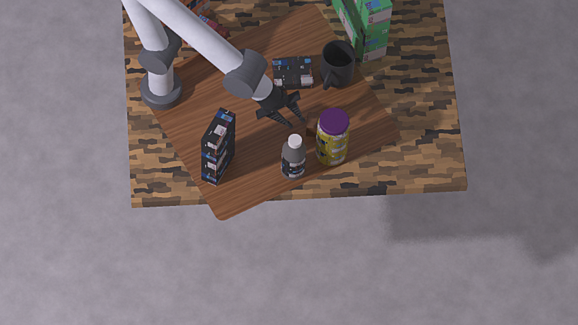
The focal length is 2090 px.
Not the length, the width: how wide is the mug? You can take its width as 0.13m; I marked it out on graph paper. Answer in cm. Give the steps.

True size = 13.0 cm (your figure)
No estimate is needed, so the answer is 13.0 cm.
